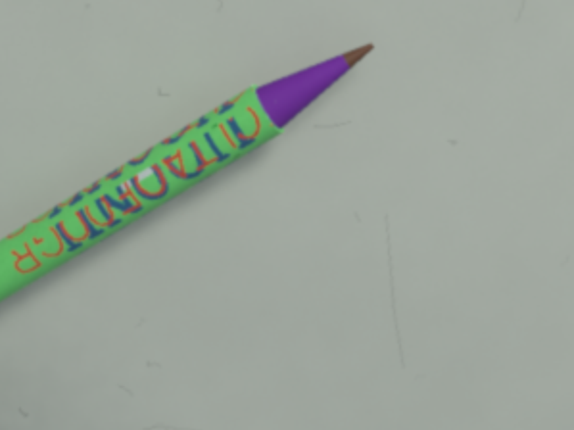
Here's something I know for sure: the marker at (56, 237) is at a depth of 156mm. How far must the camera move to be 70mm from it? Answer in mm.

86mm

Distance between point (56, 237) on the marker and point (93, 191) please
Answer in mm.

10mm

